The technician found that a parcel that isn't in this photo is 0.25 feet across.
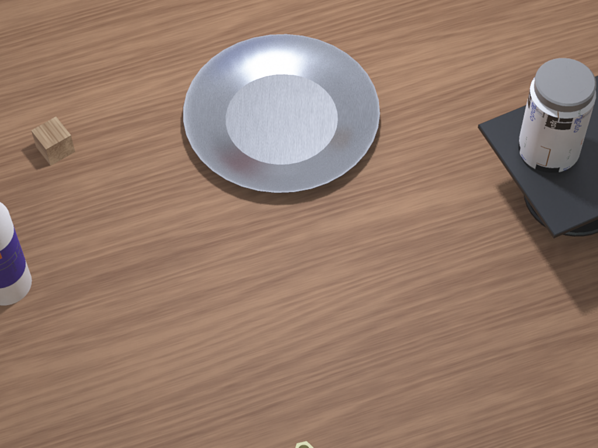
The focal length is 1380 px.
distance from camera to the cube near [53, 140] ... 5.6 feet
